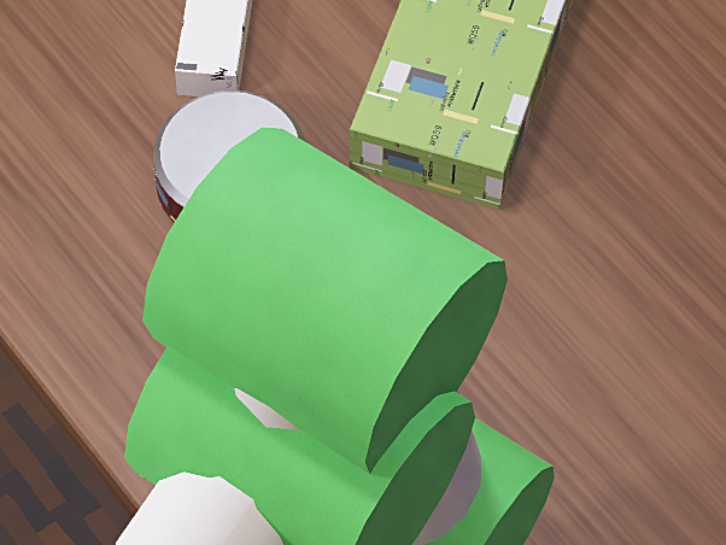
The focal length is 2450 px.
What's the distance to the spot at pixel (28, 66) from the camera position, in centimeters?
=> I'd say 141.9 cm.
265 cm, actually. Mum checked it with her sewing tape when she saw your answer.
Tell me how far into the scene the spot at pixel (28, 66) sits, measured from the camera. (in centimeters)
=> The stated value is 265 cm.
